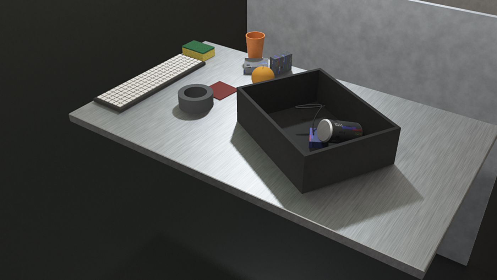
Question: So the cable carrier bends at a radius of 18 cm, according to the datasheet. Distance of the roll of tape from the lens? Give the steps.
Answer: Actual size ≈ 11.2 cm
Edges: (178, 99), (213, 98)
Size in the image = √((213 - 178)² + (99 - 98)²) = 35 px
Focal length ≈ 520 px
Distance = focal length · actual size / size in the image = 520 · 11.2 / 35 = 166.4 cm
